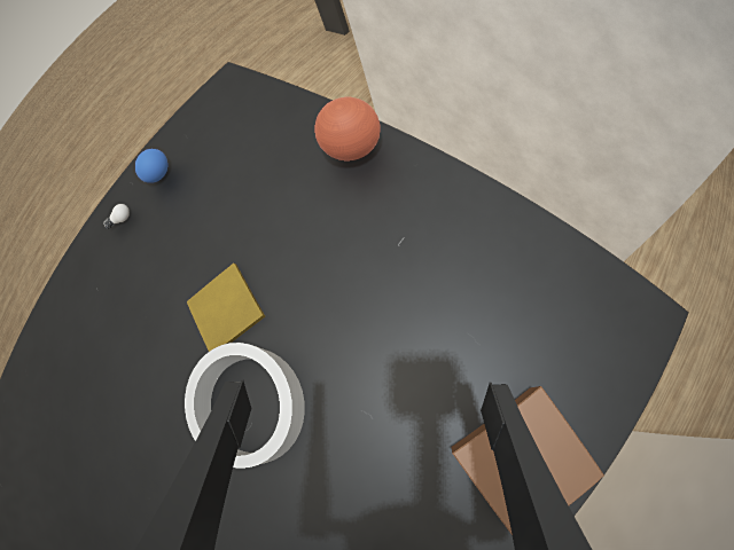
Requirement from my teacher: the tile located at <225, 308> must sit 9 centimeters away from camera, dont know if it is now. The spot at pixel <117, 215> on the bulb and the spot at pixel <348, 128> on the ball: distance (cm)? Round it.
28
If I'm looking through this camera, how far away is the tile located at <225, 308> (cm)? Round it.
30
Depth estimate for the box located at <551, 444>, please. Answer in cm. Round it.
19
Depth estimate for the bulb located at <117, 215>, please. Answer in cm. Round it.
36
